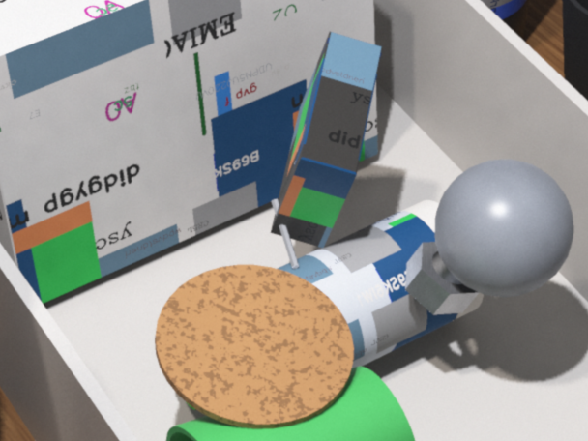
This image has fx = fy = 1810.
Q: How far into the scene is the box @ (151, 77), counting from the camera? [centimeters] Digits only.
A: 91
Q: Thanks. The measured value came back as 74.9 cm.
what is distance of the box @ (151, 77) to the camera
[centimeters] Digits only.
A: 74.9
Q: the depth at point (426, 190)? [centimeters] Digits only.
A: 84.5
